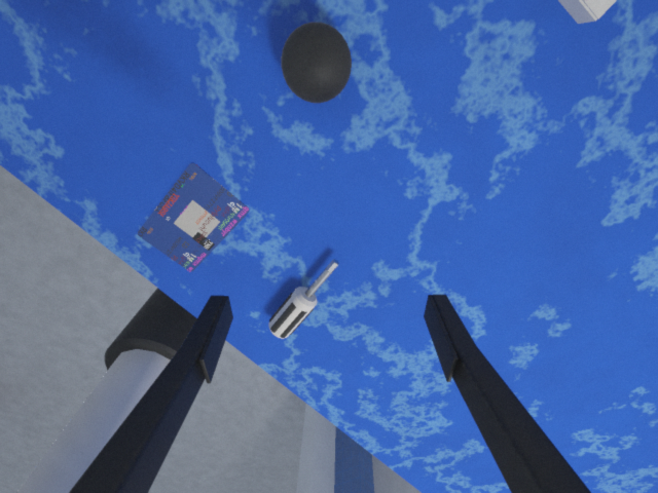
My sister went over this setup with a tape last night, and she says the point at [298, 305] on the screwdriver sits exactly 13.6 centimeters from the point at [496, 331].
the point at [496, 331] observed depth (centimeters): 21.7
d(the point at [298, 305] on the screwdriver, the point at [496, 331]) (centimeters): 13.6
